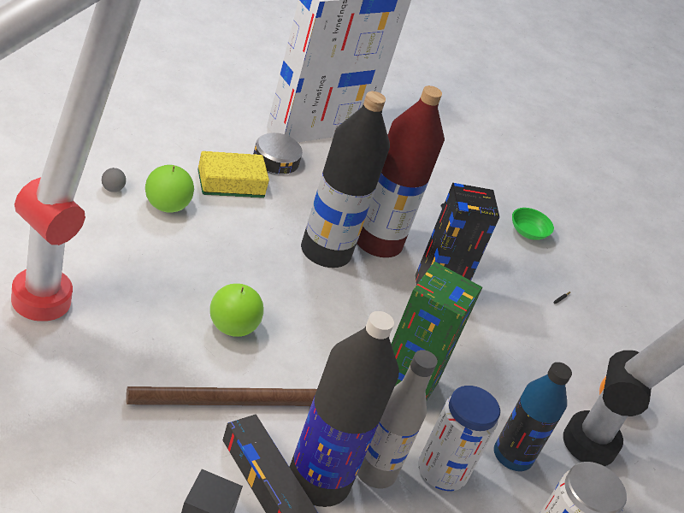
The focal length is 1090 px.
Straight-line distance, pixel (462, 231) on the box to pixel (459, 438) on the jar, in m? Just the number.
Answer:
0.37
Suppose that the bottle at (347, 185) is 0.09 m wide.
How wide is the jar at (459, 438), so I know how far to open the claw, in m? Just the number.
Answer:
0.08
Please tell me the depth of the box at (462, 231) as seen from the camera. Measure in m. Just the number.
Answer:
1.77
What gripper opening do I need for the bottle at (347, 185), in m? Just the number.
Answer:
0.09
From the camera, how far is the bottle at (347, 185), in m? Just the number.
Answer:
1.77
